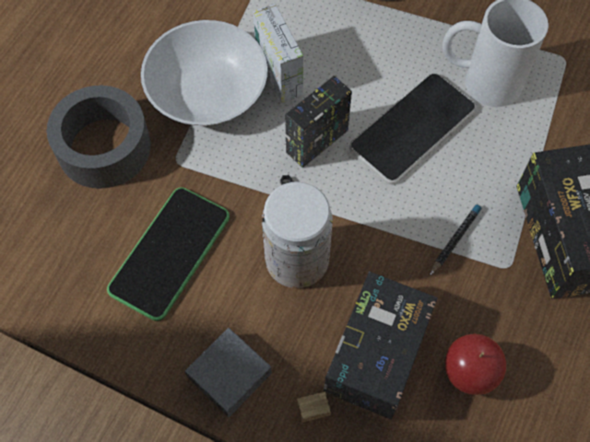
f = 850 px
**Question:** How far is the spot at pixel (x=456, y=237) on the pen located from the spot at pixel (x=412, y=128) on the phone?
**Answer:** About 0.144 m.

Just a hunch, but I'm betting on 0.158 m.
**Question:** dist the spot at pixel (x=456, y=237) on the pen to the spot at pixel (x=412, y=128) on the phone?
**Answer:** About 0.144 m.

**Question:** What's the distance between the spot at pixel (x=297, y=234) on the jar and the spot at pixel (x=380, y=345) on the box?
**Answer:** About 0.136 m.

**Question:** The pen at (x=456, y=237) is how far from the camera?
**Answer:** About 0.928 m.

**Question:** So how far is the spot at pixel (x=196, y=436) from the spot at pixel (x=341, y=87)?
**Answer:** About 0.954 m.

